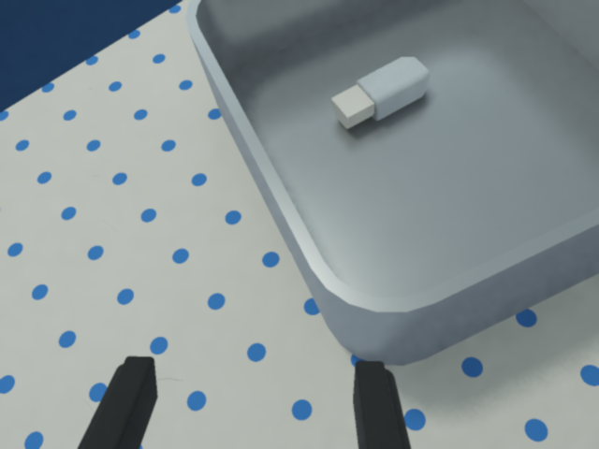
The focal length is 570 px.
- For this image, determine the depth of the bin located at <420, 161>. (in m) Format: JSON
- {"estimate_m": 0.287}
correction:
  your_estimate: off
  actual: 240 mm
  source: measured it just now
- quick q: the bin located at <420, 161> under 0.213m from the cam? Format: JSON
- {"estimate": false}
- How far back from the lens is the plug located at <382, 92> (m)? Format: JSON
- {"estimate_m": 0.244}
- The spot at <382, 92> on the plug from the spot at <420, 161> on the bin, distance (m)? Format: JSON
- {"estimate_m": 0.034}
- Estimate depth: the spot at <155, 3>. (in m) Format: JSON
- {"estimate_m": 1.356}
